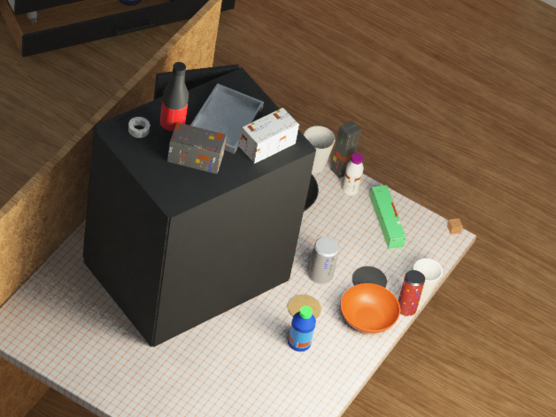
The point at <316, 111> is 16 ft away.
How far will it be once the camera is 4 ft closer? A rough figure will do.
12 ft

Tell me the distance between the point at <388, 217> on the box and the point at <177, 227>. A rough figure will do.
~2 ft

